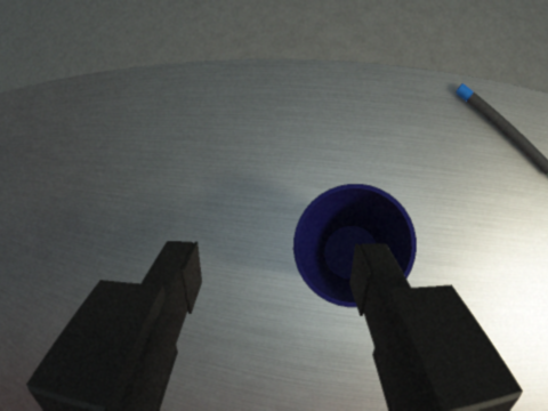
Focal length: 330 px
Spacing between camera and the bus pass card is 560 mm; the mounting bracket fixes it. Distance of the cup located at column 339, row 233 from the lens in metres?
The depth is 0.276 m.

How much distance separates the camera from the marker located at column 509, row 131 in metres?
Its depth is about 0.252 m.

